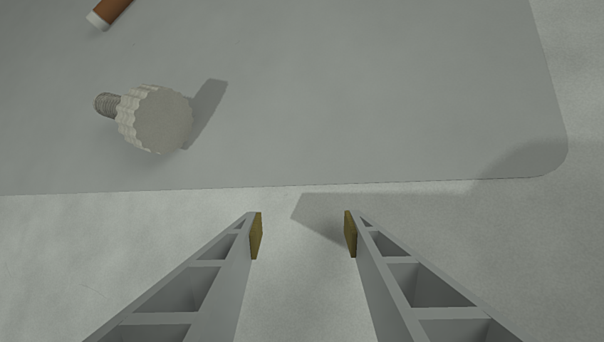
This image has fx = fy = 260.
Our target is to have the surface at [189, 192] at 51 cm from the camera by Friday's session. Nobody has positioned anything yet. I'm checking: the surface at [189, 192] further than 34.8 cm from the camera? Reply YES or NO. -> NO.
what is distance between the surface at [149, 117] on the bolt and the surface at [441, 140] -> 14.7 cm.
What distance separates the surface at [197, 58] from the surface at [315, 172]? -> 12.7 cm.
